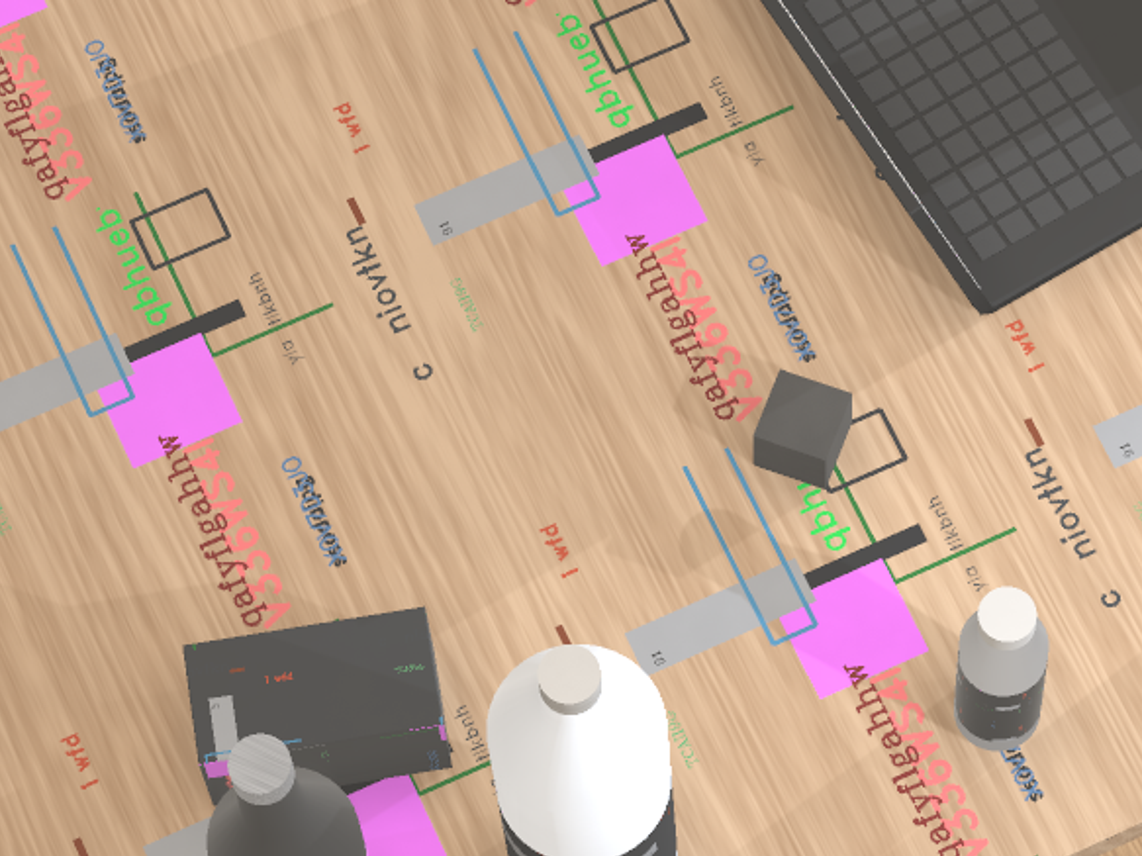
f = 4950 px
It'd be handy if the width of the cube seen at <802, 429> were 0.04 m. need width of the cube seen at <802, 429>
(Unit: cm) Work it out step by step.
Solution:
Depth ~ 266.6 cm
Opposite edges: (762, 415), (843, 443)
Span in pixels = sqrt((843 - 762)**2 + (443 - 415)**2) = 86 px
Actual span = depth * span in pixels / focal length = 266.6 * 86 / 4950 = 4.6 cm
